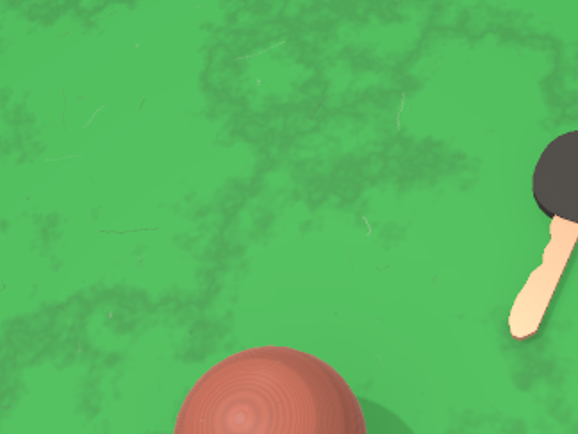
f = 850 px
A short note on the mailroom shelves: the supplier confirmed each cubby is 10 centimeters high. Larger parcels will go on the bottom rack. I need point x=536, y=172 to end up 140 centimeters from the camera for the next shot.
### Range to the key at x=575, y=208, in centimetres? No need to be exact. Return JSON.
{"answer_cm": 20}

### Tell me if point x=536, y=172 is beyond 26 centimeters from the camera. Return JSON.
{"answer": false}

